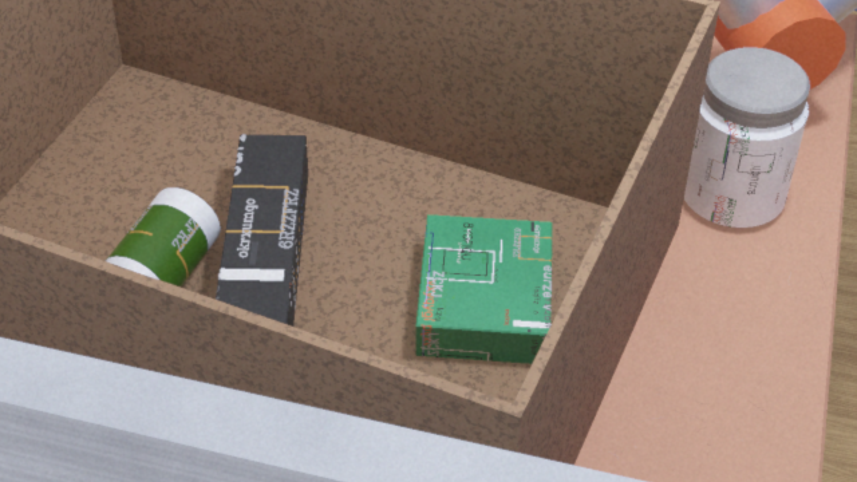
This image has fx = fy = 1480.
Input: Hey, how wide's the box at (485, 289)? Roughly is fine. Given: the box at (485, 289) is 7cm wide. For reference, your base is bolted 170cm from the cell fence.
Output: 7cm
